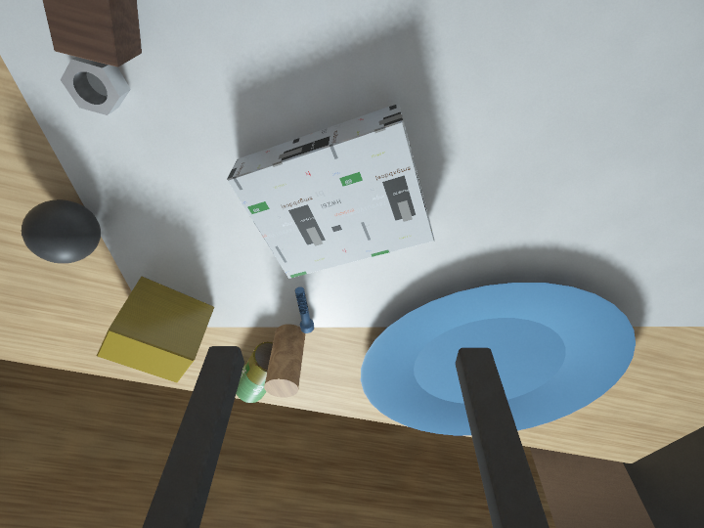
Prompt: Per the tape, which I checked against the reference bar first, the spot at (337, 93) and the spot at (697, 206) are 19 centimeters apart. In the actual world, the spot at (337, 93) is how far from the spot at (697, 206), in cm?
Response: Straight line: 19 centimeters.

